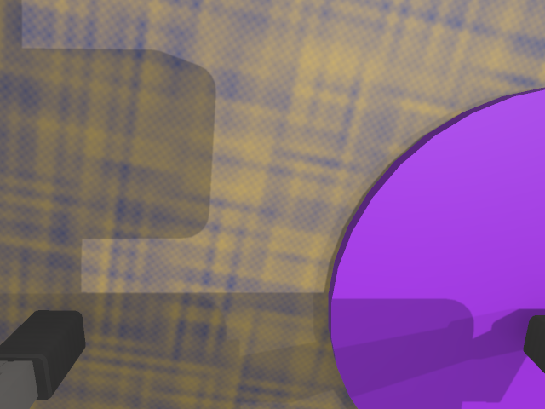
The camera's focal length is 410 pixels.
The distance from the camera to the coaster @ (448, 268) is 92 mm.
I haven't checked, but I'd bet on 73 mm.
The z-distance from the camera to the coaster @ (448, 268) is 92 mm.
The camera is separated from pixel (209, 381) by 101 mm.
